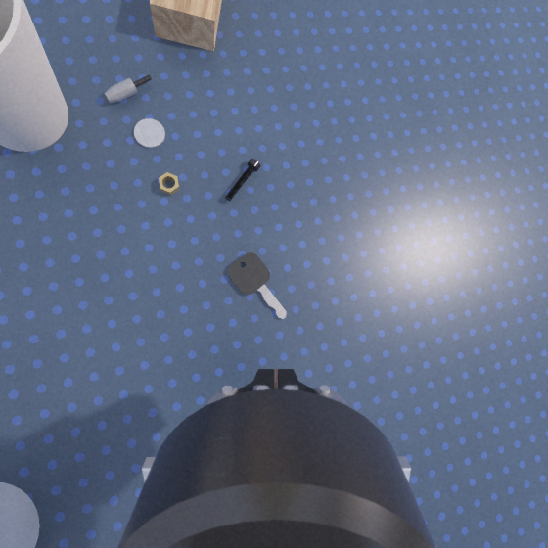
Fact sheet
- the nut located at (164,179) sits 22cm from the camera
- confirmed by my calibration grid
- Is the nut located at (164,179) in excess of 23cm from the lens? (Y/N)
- N
